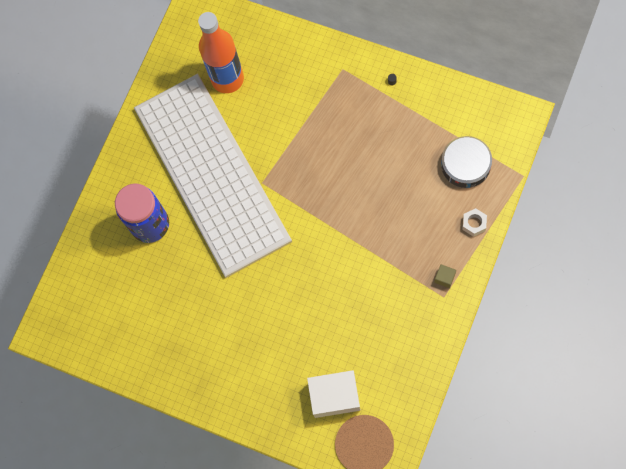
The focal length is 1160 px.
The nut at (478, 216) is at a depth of 197 cm.
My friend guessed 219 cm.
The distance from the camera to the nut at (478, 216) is 197 cm.
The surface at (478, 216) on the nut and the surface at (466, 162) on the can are 9 cm apart.
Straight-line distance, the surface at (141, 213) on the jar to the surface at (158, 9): 127 cm.
